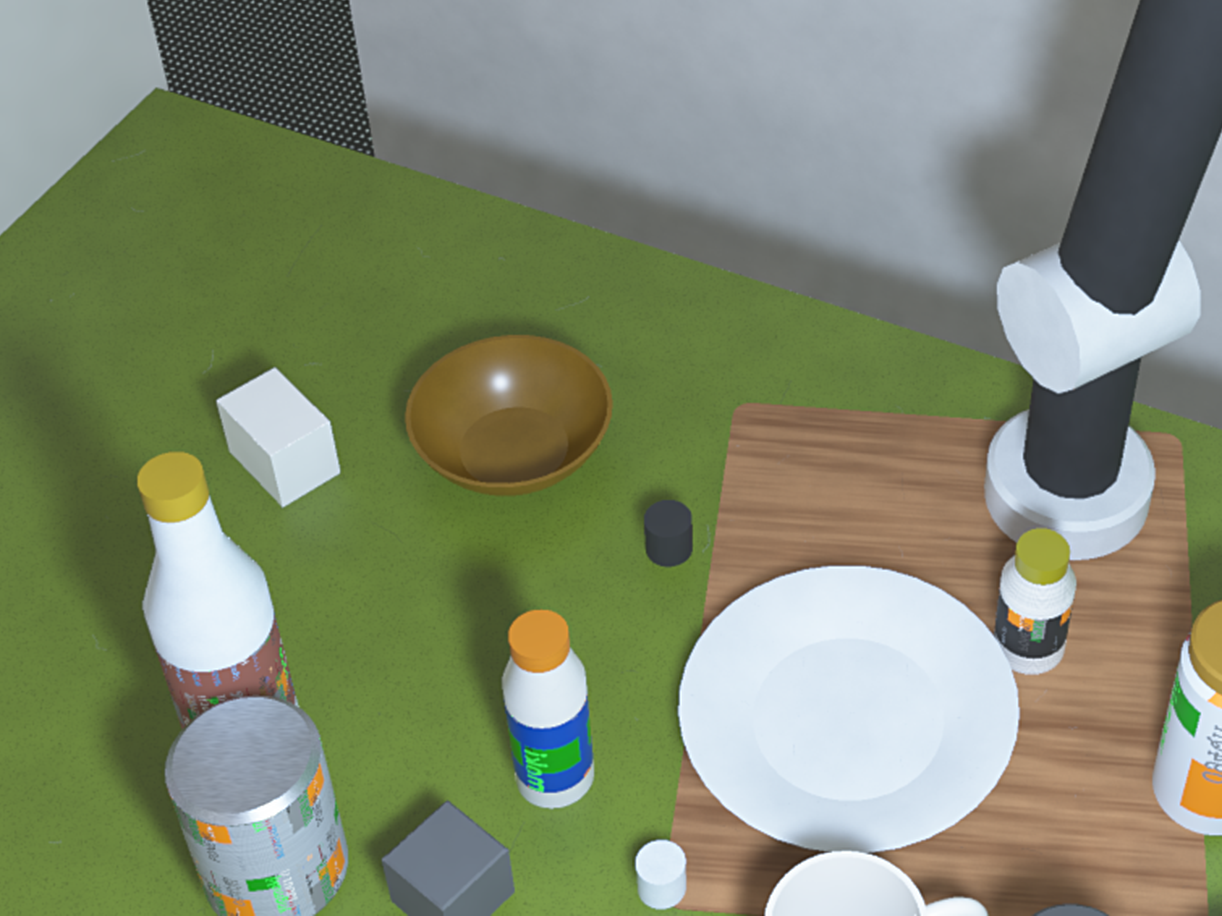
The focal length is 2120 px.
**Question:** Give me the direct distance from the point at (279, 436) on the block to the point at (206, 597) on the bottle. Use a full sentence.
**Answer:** The direct distance between the point at (279, 436) on the block and the point at (206, 597) on the bottle works out to 23.5 cm.

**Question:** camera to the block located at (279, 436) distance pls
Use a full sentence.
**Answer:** In camera coordinates, the block located at (279, 436) has a depth of 126.6 cm.

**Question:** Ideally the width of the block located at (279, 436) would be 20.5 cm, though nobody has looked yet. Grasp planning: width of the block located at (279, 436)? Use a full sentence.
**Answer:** Measured across, the block located at (279, 436) comes to 6 cm.

